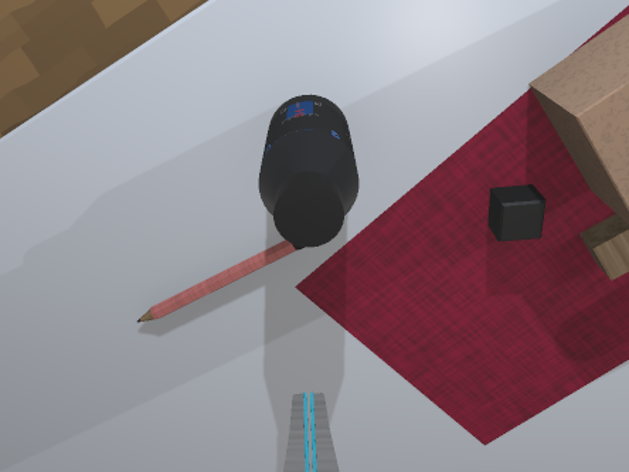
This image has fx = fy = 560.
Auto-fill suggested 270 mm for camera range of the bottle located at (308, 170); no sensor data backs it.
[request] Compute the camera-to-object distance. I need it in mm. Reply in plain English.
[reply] The bottle located at (308, 170) sits 245 mm from the camera.
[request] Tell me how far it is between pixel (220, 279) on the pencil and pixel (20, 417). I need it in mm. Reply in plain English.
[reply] From pixel (220, 279) on the pencil to pixel (20, 417) it is 219 mm.
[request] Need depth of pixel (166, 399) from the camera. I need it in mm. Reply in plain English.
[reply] The distance between the lens and pixel (166, 399) is 431 mm.
